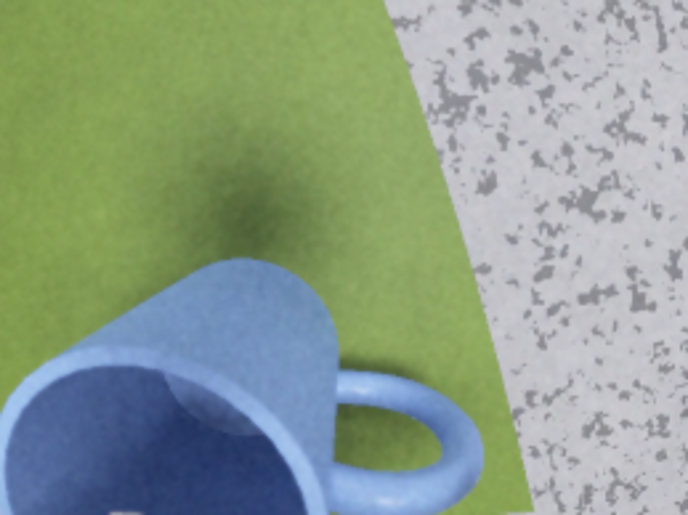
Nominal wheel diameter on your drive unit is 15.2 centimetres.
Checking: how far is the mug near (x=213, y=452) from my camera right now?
It's about 17.1 centimetres away.
